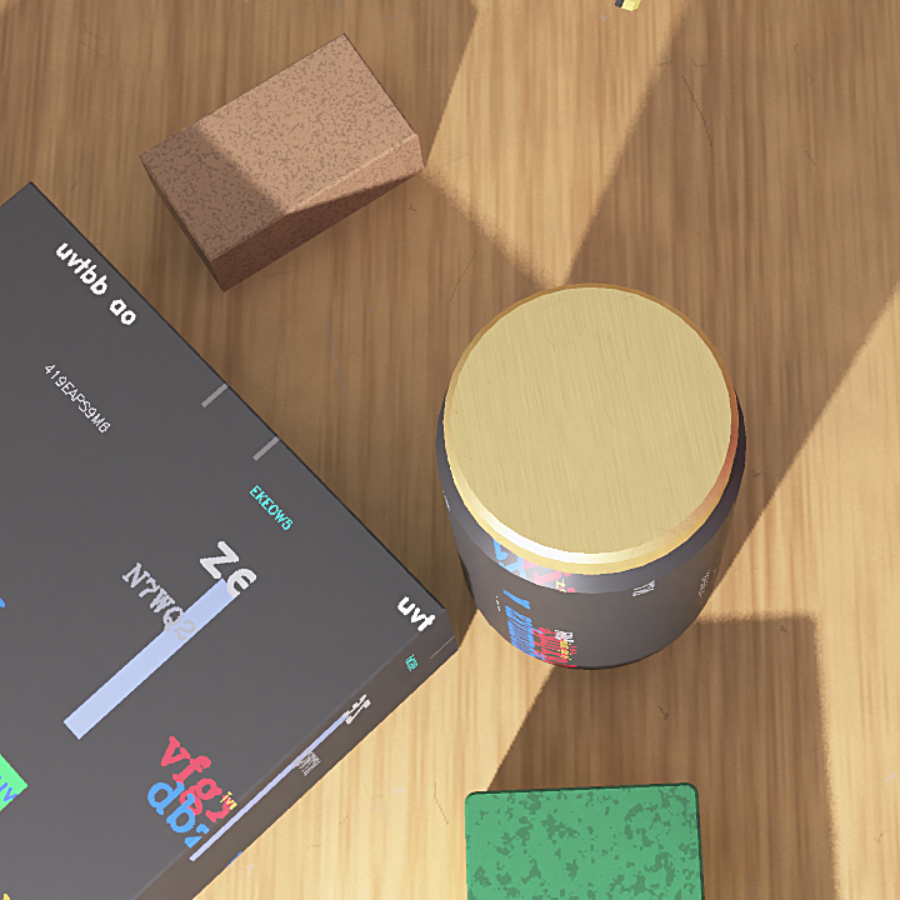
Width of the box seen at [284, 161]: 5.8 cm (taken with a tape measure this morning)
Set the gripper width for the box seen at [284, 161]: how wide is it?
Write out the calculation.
True size ≈ 5.8 cm (given)
There's nothing to calculate: the width is 5.8 cm.
